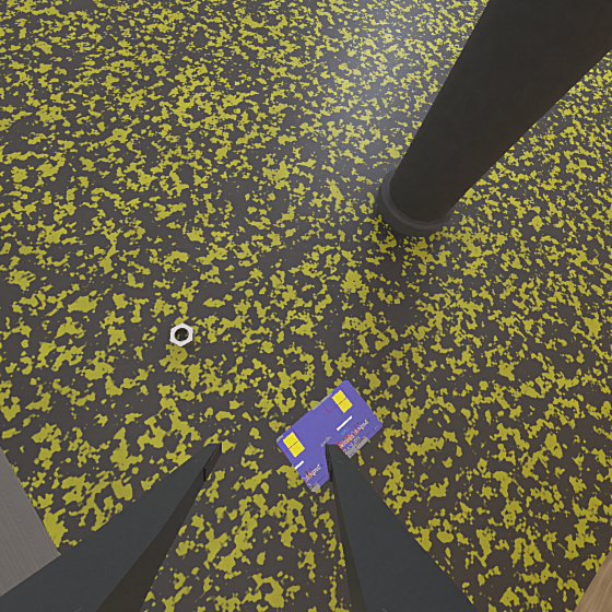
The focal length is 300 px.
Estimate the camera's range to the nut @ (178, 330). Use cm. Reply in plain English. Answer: 28.1 centimeters.
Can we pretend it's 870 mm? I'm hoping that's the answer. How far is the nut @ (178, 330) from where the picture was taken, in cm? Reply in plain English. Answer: 28.1 centimeters from the camera.
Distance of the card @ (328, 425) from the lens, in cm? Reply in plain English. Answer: That's 27.6 centimeters.
